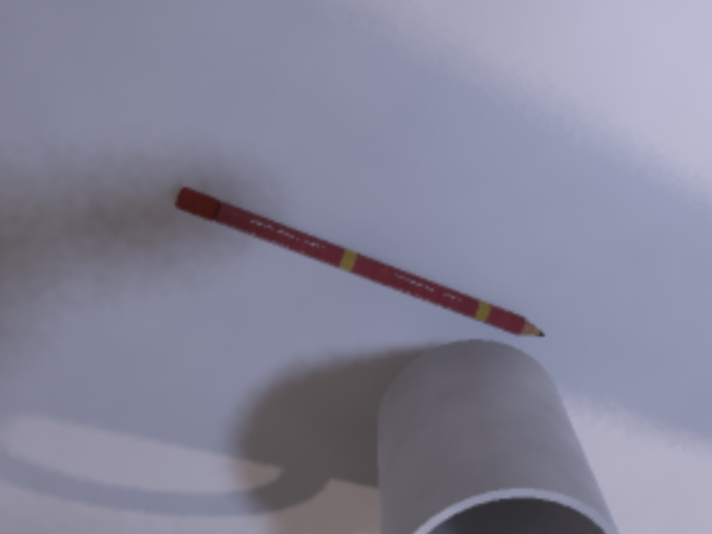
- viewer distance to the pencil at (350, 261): 36 centimeters.
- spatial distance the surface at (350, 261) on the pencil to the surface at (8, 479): 16 centimeters.
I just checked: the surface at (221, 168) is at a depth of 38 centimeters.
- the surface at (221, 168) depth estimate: 38 centimeters.
